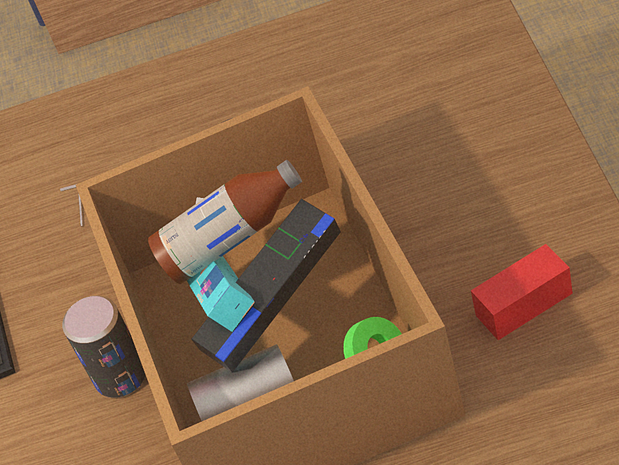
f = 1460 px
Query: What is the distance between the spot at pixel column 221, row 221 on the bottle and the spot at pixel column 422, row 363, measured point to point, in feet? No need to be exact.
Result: About 1 ft apart.
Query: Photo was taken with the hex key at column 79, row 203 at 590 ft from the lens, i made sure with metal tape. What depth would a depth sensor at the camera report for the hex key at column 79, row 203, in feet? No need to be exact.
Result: It looks closer to 6 ft, so I'd double-check that 590 ft.
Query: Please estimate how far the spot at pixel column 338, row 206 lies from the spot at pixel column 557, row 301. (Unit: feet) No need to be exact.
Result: About 1 ft, straight-line.
